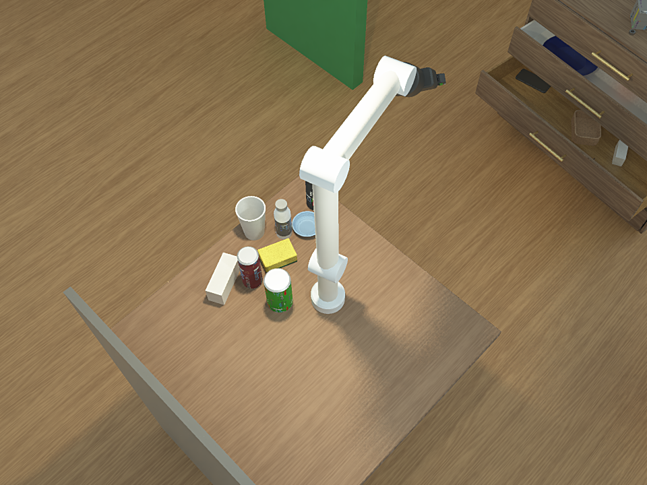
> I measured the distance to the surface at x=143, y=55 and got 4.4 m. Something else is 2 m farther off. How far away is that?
6.4 m
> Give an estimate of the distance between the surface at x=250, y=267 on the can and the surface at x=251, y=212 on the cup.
0.28 m
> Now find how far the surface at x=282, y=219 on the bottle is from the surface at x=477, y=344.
0.76 m
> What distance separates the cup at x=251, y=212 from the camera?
2.42 m
